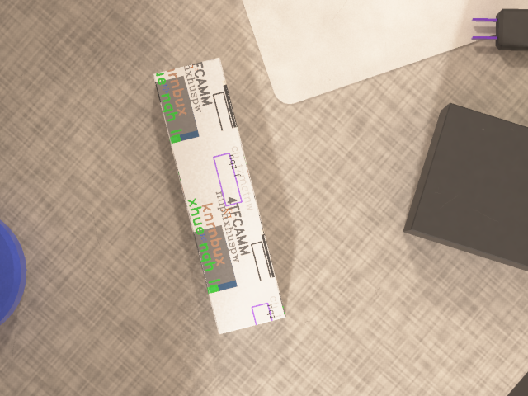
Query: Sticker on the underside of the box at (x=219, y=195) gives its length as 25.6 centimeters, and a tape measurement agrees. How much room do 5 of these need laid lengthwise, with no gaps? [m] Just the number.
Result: 1.28
